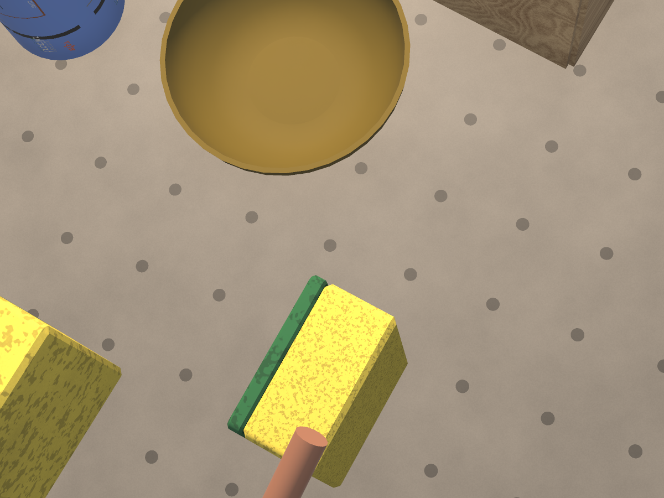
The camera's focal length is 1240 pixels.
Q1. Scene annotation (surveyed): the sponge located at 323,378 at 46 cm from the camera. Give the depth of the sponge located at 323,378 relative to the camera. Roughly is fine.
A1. 46 cm

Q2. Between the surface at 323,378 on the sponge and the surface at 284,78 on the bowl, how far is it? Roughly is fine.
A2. approximately 36 cm

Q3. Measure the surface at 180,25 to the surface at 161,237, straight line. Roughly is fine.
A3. approximately 13 cm

